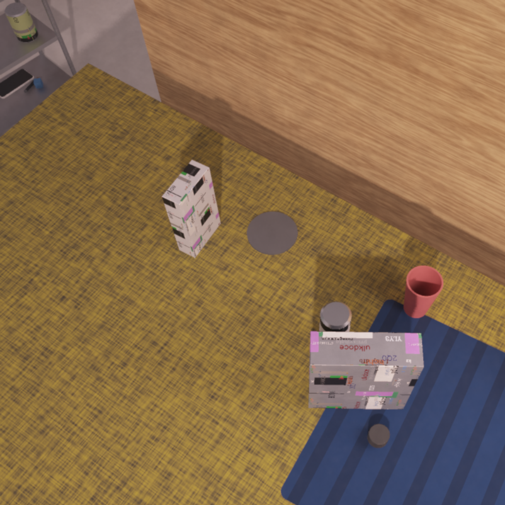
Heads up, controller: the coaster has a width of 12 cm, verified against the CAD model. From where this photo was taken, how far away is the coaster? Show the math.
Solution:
Actual size = 12.0 cm (as stated)
Edges: (247, 233), (297, 233)
Size in pixels = 297 - 247 = 50 px
Focal length ≈ 600 px
Depth = focal length · actual size / size in pixels = 600 · 12.0 / 50 = 144.0 cm
